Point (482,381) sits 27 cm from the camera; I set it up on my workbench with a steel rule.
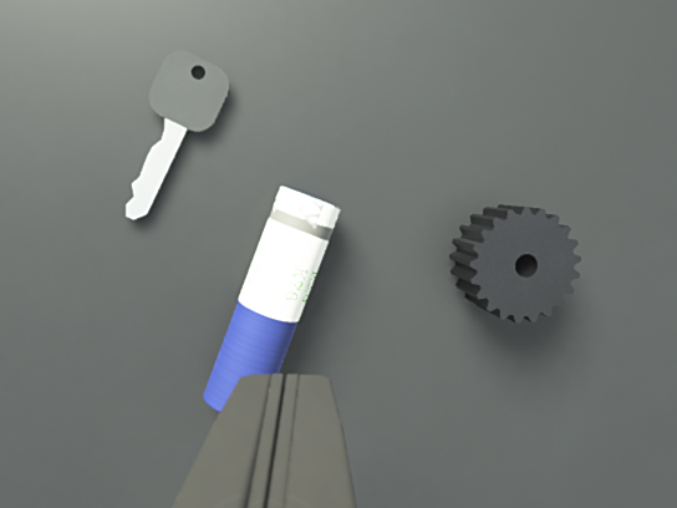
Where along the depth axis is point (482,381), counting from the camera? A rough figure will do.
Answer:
27 cm.
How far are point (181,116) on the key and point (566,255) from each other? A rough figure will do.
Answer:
~16 cm.
